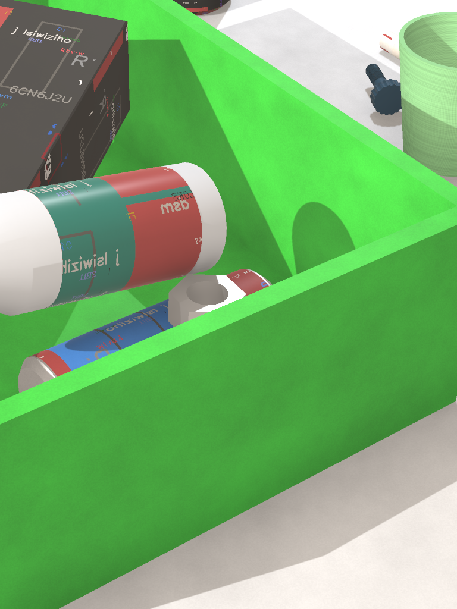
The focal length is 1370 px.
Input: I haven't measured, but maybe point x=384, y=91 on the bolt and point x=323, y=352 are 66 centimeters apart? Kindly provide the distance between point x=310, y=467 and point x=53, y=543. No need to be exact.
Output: 15 centimeters
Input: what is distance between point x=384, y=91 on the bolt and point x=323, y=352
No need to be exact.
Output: 36 centimeters
